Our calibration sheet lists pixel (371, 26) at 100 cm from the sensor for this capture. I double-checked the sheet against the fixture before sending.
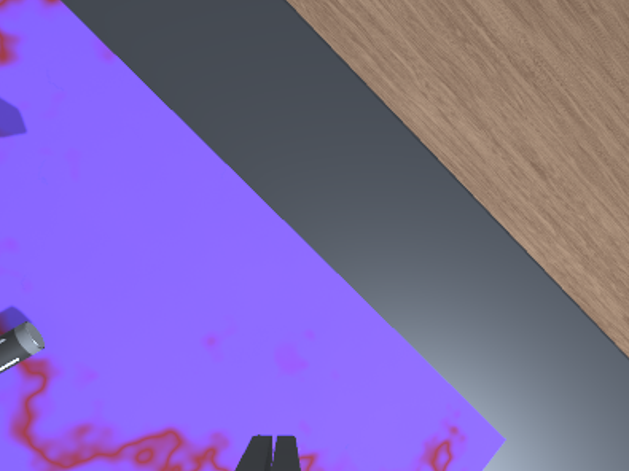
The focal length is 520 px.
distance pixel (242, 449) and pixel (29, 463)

7 cm

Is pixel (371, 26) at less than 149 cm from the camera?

yes

